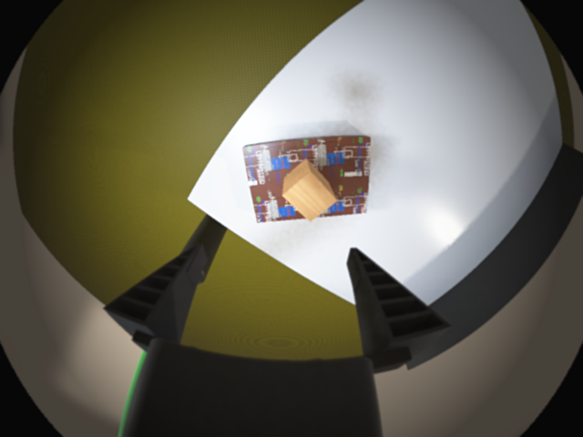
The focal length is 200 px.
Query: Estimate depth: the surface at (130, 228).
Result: approximately 141.1 cm
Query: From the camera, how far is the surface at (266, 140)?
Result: approximately 29.6 cm
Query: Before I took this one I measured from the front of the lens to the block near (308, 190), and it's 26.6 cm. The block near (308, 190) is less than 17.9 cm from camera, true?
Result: no
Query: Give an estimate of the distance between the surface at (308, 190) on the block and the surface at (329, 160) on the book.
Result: approximately 8.9 cm
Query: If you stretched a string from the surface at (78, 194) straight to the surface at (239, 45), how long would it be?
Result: approximately 236.6 cm
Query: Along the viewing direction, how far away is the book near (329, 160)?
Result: approximately 31.8 cm
